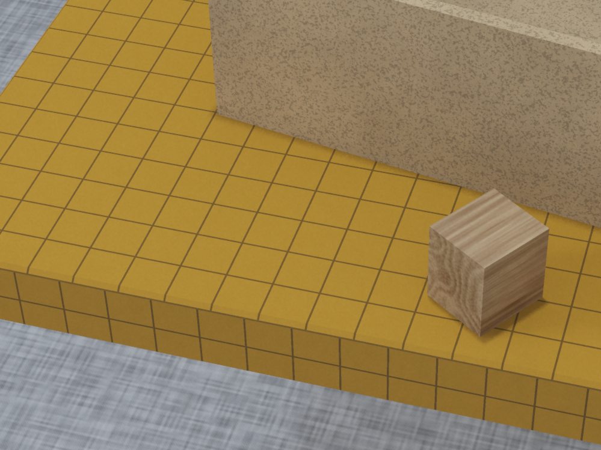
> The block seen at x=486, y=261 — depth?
Roughly 0.549 meters
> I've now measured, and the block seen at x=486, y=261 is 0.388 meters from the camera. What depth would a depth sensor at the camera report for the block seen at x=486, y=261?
0.388 meters
